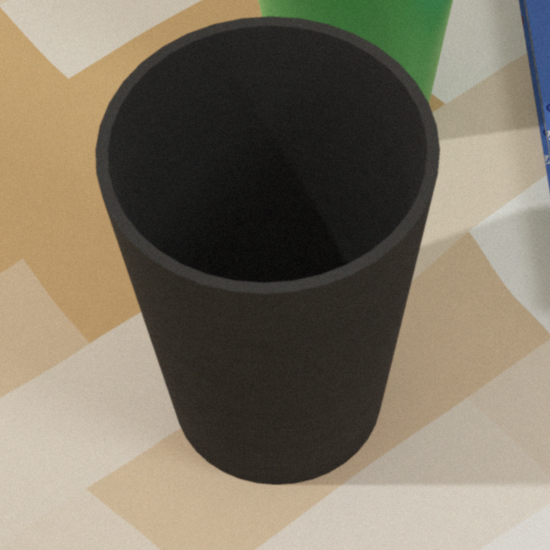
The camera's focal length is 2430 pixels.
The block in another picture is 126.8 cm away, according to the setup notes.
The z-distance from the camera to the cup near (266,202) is 65 cm.
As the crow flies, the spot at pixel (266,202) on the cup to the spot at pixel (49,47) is 12.6 cm.
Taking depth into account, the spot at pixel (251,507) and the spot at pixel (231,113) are 10.9 cm apart.
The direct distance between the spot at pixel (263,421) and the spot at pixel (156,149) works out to 7.5 cm.
